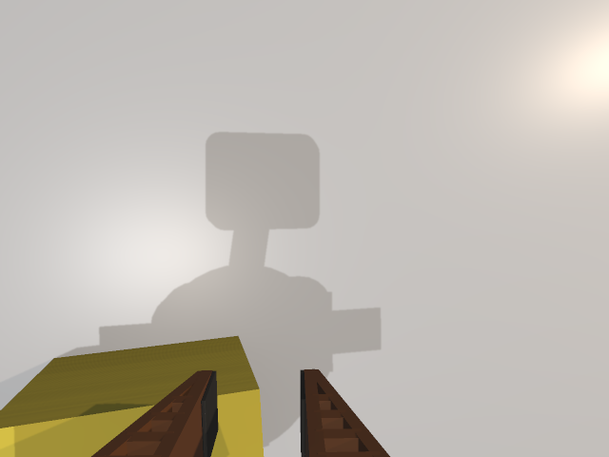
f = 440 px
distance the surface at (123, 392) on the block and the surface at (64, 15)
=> 5.8 inches
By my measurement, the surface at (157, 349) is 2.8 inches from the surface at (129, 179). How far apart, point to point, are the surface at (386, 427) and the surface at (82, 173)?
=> 7 inches
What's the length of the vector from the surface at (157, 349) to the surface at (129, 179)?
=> 2.8 inches
